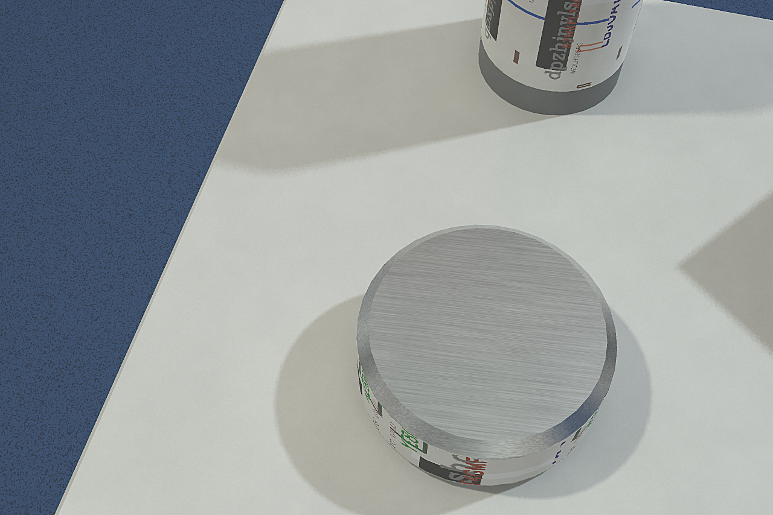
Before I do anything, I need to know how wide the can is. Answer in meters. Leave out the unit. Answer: 0.083
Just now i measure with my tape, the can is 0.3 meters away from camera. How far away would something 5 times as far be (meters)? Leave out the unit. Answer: 1.5
